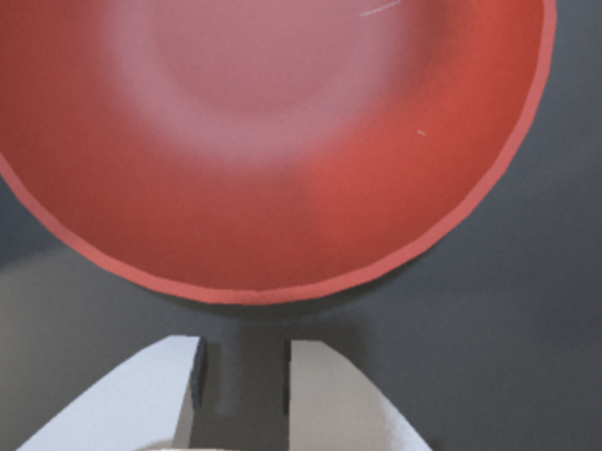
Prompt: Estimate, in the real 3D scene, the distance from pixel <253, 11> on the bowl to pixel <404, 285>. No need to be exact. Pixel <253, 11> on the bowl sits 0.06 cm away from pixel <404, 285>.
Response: Roughly 8 cm. The 0.06 cm figure must have the wrong number or unit.

